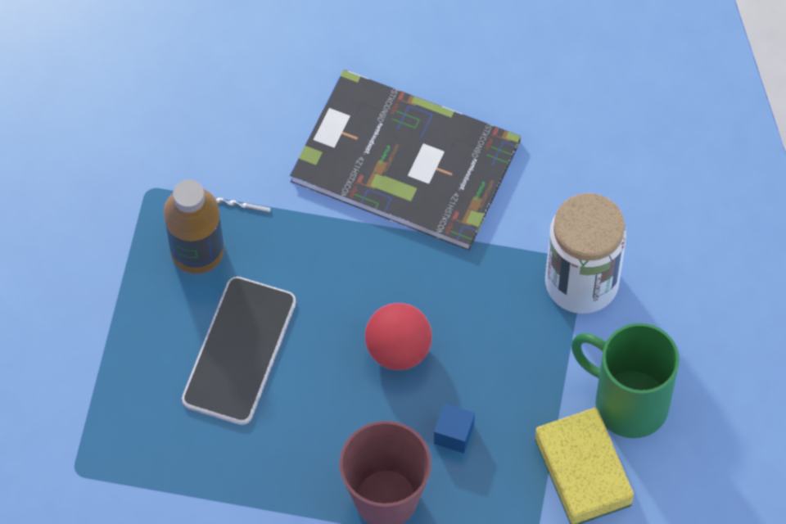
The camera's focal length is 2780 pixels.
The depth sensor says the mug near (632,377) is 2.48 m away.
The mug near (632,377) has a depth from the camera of 2.48 m.
